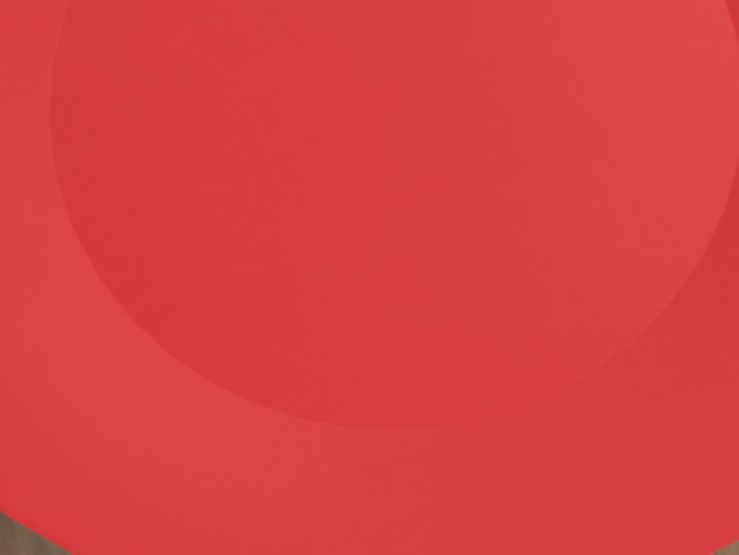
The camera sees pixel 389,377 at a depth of 26.7 cm.
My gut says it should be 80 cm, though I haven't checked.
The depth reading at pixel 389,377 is 26.7 cm.
